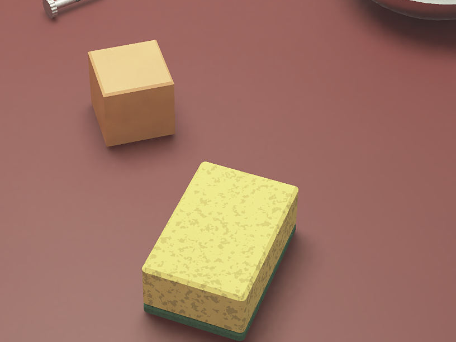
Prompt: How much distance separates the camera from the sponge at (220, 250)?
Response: 729 mm

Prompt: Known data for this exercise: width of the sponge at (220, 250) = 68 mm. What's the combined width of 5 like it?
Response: 340 mm

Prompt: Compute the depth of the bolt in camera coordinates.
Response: 935 mm

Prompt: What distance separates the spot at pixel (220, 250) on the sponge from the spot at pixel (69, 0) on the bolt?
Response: 275 mm

